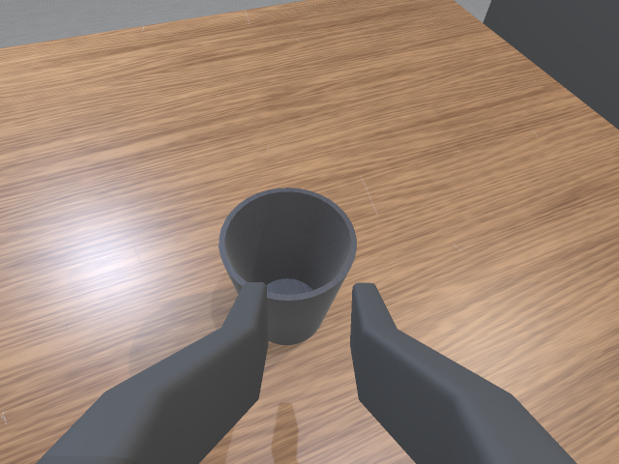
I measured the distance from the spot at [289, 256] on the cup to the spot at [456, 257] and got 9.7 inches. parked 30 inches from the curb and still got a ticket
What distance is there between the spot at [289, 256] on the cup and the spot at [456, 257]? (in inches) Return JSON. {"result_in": 9.7}
